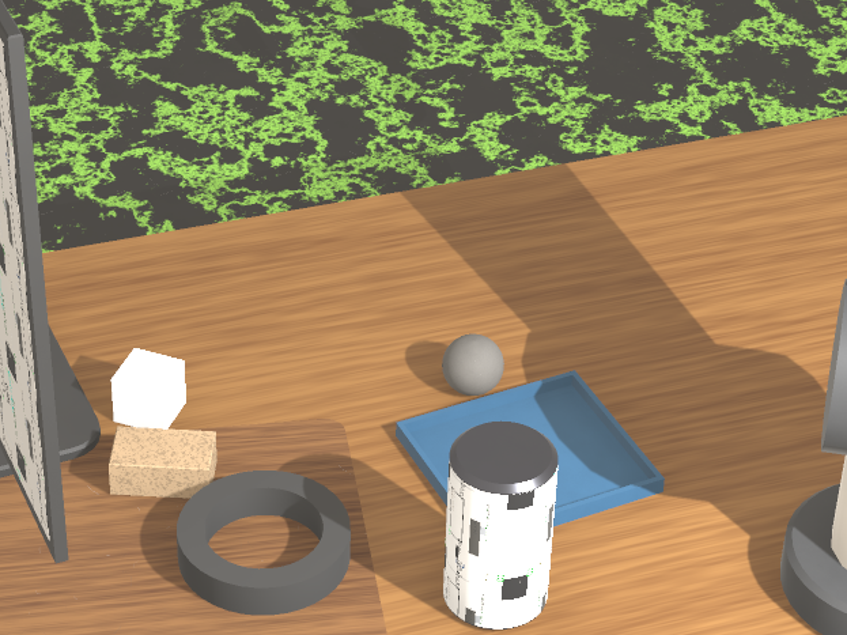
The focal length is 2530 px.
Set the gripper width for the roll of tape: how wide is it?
Just about 0.11 meters.
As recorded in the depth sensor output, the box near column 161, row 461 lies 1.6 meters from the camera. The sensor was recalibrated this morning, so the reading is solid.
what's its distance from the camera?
1.6 meters.
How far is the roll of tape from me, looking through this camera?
It's 1.52 meters away.
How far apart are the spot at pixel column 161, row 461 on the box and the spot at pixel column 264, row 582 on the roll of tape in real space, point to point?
It comes to 0.13 meters.
